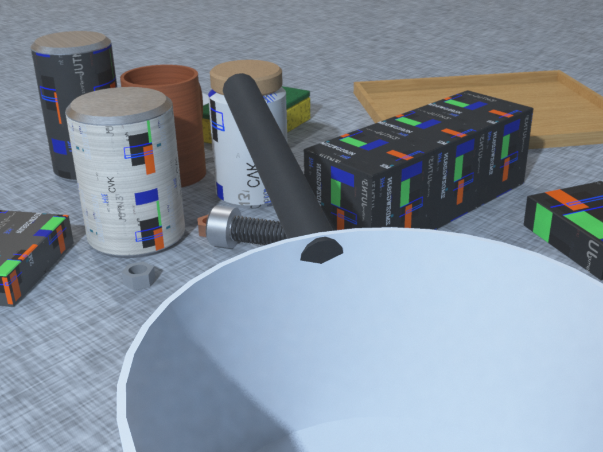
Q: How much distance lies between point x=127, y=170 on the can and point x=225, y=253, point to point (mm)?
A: Looks like 95 mm.
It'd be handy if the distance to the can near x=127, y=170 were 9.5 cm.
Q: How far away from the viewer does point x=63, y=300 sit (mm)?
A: Somewhere near 521 mm.
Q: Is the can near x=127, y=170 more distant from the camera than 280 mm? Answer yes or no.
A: yes
